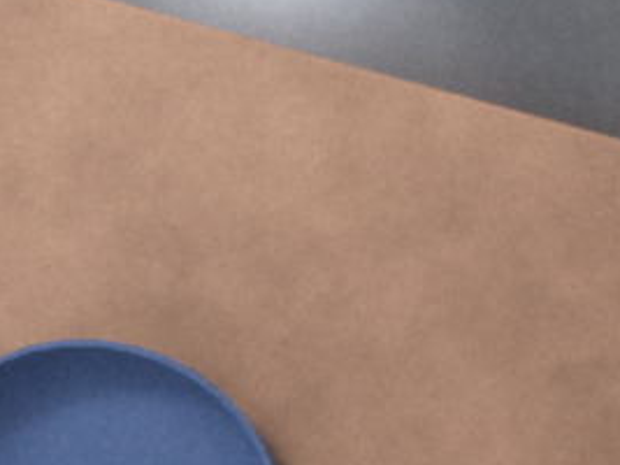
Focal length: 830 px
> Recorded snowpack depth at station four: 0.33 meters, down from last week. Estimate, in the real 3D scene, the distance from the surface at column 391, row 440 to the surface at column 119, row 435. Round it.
0.14 meters.
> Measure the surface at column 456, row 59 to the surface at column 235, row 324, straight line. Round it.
0.85 meters.
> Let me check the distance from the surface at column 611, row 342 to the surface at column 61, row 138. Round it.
0.28 meters.
